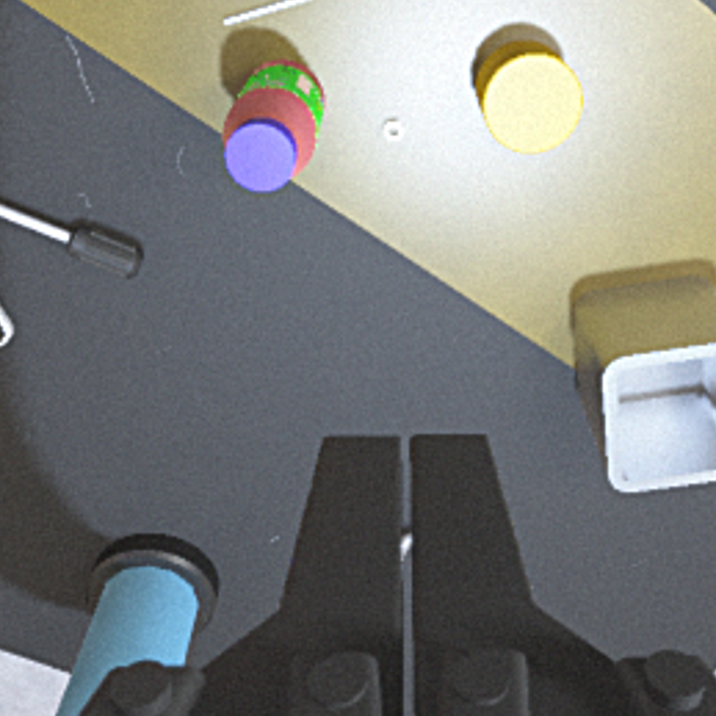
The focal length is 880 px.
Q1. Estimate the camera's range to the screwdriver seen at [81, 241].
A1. approximately 503 mm

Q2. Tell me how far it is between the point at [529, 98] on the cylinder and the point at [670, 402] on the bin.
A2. approximately 233 mm

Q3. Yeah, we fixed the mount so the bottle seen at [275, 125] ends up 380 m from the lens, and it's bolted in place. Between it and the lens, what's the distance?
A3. It looks closer to 380 mm, so I'd double-check that 380 m.

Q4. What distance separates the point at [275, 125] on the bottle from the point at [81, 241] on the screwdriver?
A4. approximately 174 mm

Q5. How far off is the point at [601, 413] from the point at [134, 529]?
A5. approximately 336 mm

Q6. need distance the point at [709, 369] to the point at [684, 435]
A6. approximately 48 mm

